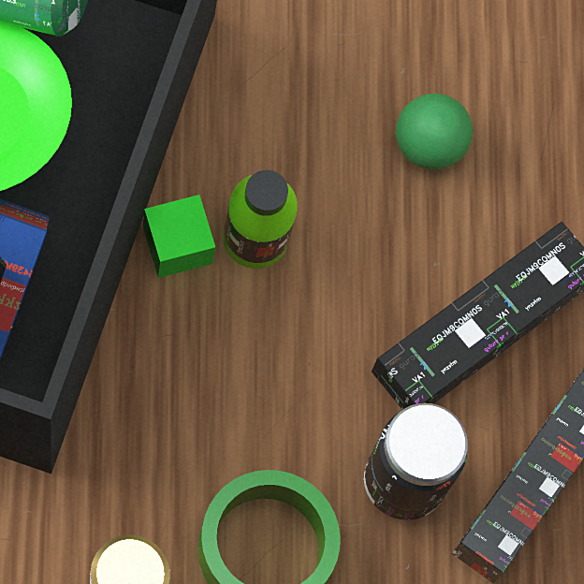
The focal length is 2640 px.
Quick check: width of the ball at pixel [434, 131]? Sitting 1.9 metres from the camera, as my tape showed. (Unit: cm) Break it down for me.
Depth ≈ 190.0 cm (your figure)
Endpoints: (396, 131), (472, 131)
Span in the image = 472 - 396 = 76 px
Real span = depth · span in the image / focal length = 190.0 · 76 / 2640 = 5.5 cm
